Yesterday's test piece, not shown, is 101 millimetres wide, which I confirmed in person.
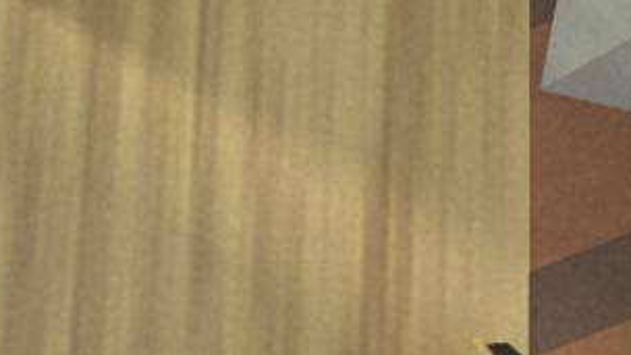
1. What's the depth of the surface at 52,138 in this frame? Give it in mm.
~106 millimetres.
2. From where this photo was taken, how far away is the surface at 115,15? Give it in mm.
~111 millimetres.
